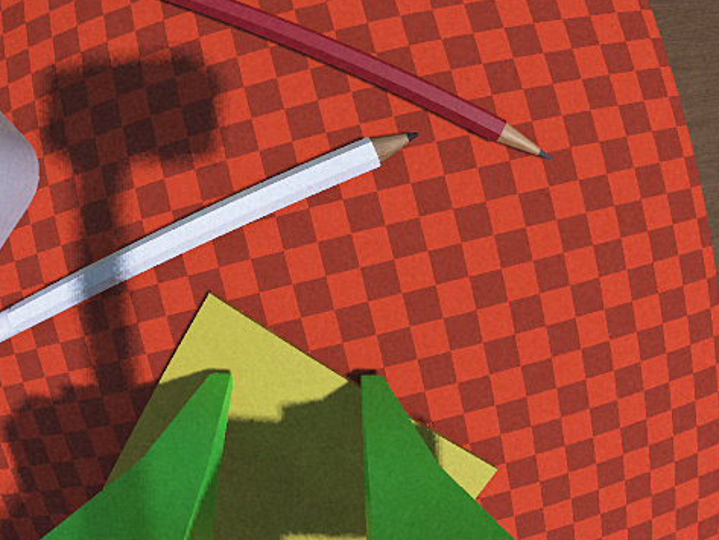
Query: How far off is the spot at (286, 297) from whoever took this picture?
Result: Somewhere near 5.9 inches.
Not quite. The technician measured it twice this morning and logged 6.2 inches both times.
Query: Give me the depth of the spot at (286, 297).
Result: 6.2 inches from the camera.
